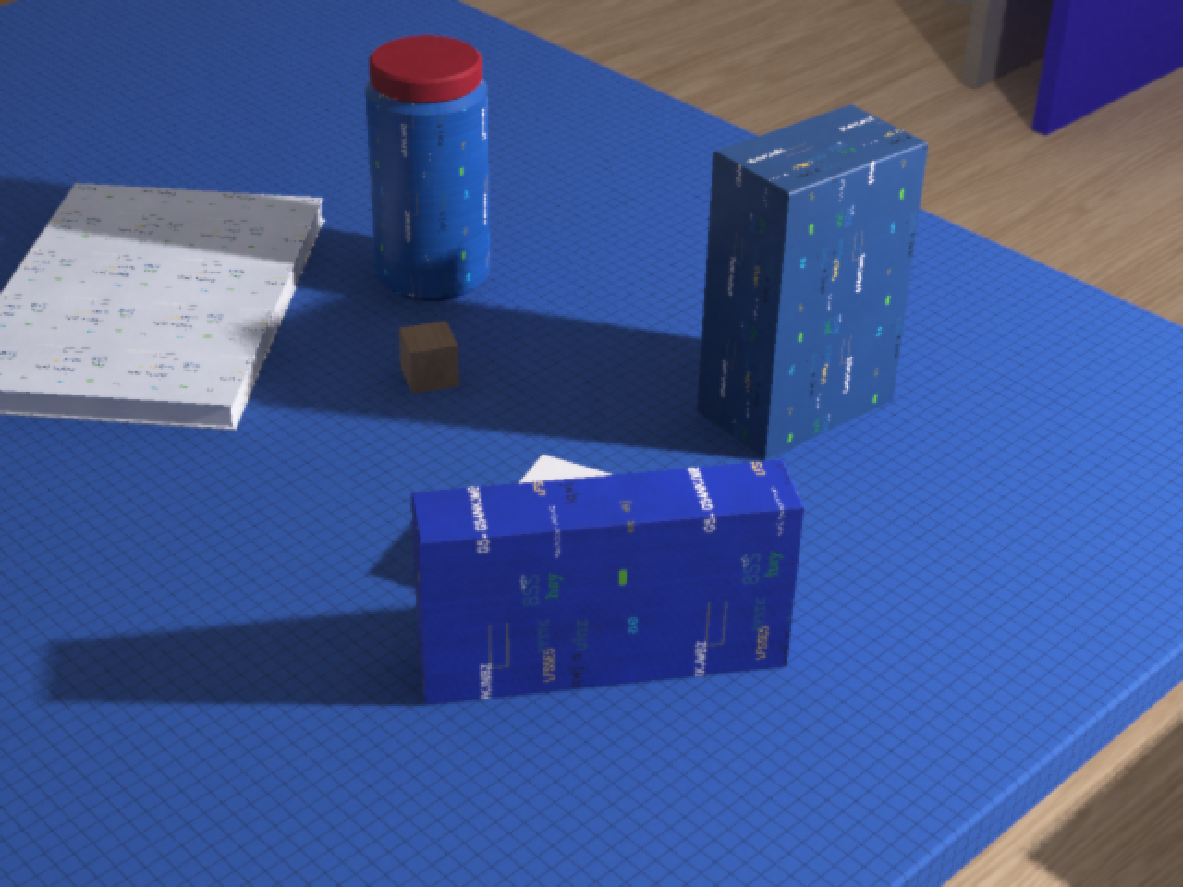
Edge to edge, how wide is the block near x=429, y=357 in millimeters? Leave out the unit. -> 31
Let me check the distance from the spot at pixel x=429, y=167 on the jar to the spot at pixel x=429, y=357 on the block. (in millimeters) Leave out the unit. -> 115
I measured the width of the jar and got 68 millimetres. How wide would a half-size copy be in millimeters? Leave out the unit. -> 34
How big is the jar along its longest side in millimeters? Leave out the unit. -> 155
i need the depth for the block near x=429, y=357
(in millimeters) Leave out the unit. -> 1039
